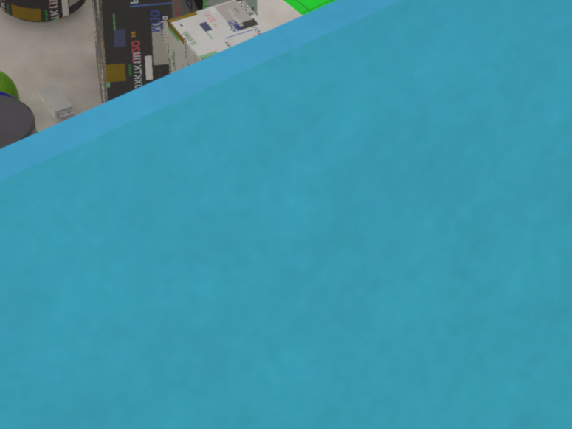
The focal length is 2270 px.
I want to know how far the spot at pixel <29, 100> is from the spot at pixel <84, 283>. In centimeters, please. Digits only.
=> 93.9
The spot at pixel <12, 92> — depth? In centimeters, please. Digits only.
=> 199.6
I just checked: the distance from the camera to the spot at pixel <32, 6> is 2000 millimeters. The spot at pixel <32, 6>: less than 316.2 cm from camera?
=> yes
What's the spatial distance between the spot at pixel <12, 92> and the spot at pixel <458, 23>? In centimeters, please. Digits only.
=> 79.7
